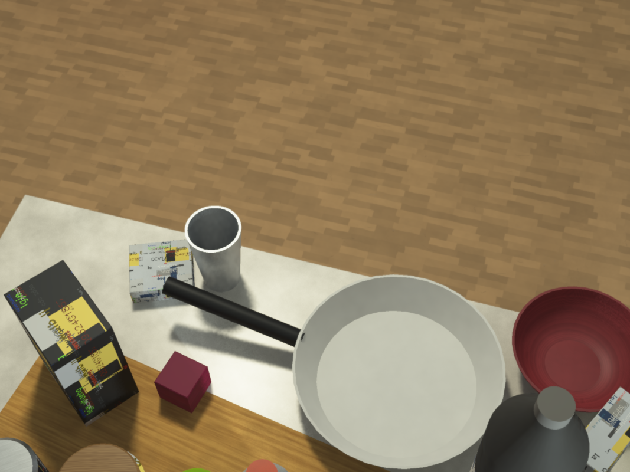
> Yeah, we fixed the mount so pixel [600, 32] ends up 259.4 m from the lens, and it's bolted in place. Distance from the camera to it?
I think there's been a mix-up: it looks like 259.4 centimetres, not 259.4 m.
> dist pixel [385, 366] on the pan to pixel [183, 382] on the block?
23.6 centimetres
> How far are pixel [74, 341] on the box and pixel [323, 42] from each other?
179.9 centimetres
